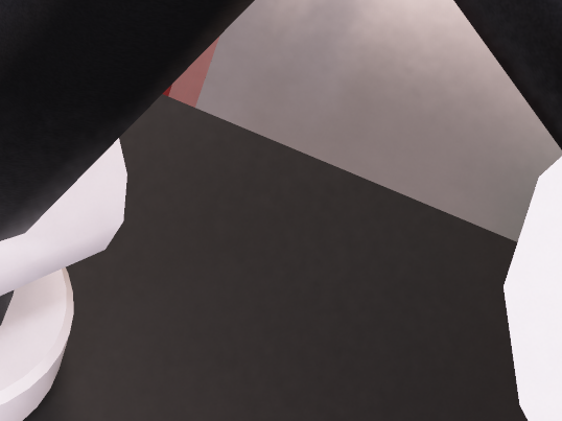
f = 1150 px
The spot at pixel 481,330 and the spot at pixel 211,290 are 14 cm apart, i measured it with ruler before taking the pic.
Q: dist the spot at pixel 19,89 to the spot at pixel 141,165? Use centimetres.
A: 28.8 cm
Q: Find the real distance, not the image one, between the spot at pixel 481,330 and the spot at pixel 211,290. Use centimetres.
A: 14 cm
